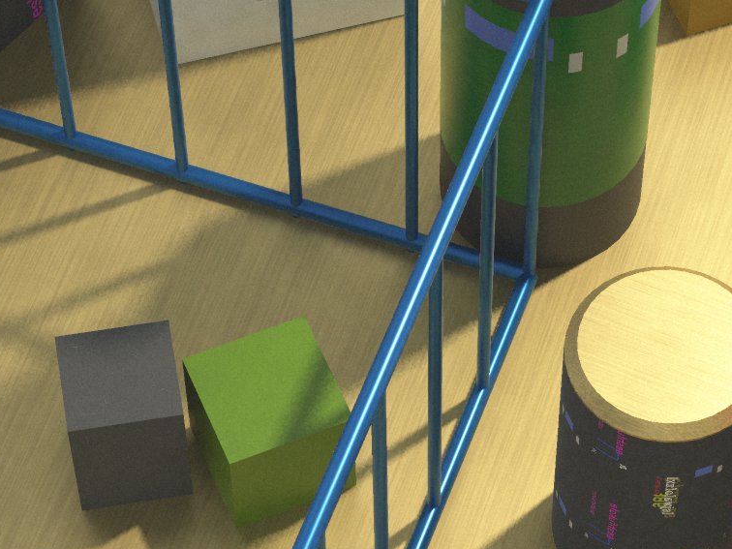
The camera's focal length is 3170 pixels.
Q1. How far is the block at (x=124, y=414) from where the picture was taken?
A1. ~107.8 cm.

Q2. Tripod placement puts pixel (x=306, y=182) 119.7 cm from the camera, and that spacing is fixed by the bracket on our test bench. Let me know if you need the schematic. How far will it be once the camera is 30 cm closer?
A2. 89.7 cm.

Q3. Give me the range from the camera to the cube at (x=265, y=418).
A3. ~108.6 cm.

